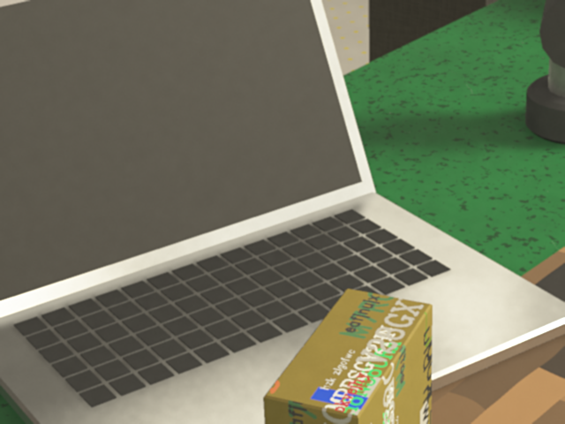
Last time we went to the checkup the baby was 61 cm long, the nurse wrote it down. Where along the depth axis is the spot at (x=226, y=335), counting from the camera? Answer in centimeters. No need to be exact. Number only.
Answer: 83
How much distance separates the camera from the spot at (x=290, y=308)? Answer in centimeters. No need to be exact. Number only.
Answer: 86
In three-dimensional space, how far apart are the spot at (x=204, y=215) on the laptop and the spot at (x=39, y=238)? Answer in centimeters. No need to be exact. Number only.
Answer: 12
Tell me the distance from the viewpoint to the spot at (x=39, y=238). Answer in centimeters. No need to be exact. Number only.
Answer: 88
